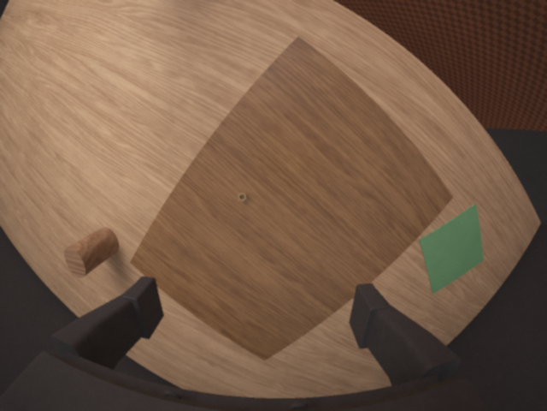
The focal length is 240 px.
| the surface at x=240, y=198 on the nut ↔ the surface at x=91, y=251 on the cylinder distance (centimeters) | 22.9 |
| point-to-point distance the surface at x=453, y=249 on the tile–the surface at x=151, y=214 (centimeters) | 43.9 |
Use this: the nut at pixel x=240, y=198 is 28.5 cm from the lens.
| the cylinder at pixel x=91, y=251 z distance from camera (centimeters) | 26.4 |
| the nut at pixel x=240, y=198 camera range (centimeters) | 28.5 |
